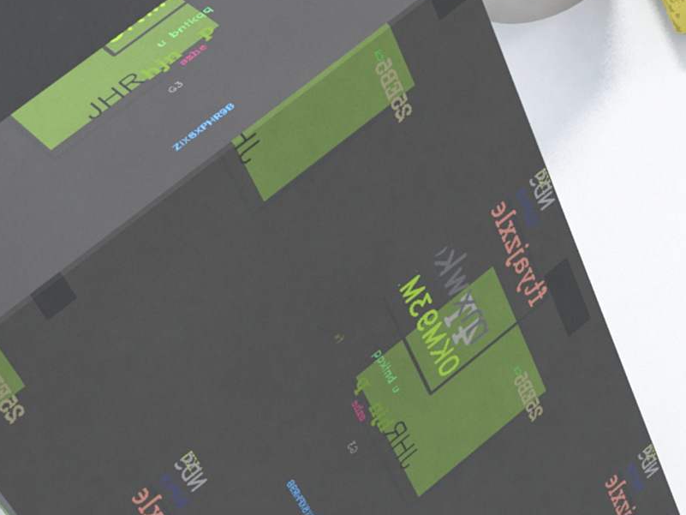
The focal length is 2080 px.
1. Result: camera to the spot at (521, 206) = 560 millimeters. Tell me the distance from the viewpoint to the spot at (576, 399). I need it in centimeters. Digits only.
60.9
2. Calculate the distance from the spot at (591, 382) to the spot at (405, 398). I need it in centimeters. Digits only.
7
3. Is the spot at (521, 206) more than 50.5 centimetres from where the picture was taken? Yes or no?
yes
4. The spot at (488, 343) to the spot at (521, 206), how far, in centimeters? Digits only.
4.2
